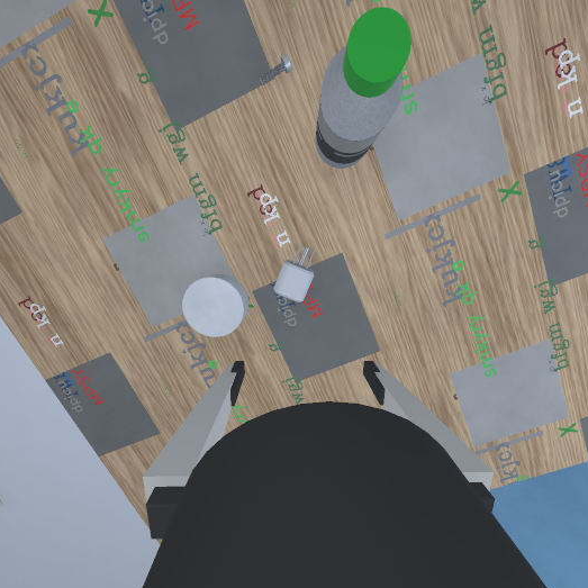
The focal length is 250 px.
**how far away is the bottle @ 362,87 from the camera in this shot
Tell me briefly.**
0.129 metres or so.

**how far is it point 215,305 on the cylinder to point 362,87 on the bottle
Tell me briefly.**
approx 0.195 metres

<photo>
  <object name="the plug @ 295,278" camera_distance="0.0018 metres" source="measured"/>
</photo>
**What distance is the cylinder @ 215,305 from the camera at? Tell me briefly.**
Roughly 0.24 metres from the viewpoint.

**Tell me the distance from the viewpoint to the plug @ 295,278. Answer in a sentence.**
That 0.0018 metres doesn't fit this picture. I'd estimate 0.221 metres.

